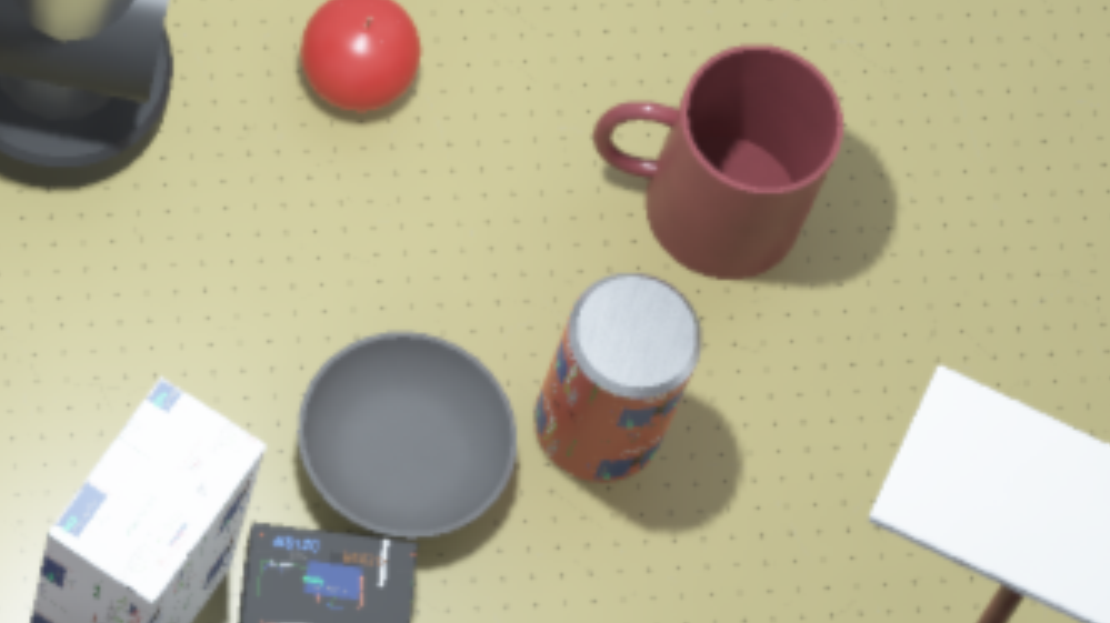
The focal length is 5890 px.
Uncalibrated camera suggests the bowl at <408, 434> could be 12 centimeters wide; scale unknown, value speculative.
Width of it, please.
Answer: The physical width of the bowl at <408, 434> comes out to 11 centimeters.
